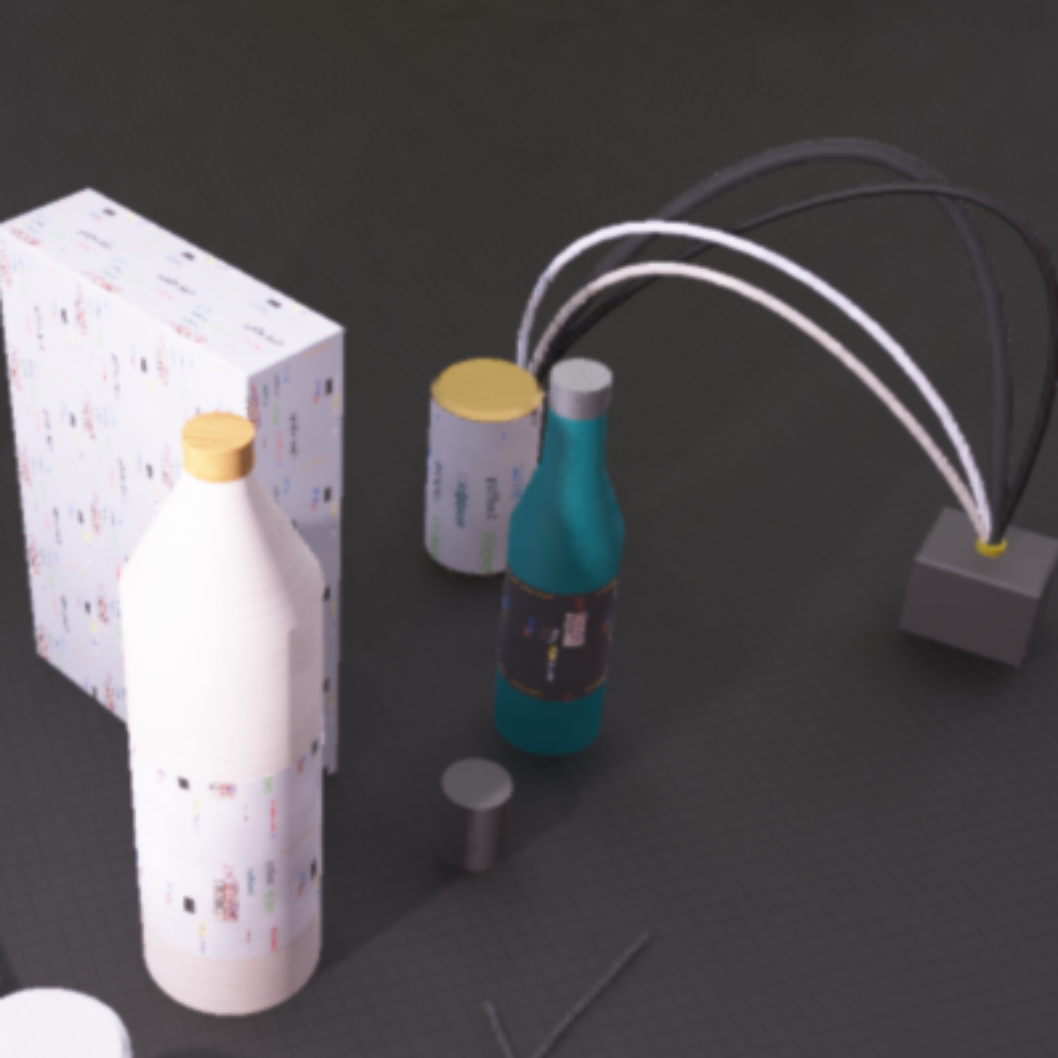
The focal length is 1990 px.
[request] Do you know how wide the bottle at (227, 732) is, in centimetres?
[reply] Around 8.4 cm
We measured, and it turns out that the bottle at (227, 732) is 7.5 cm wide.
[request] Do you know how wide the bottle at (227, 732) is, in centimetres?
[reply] 7.5 cm
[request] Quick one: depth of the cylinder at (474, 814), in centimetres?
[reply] Around 90.4 cm
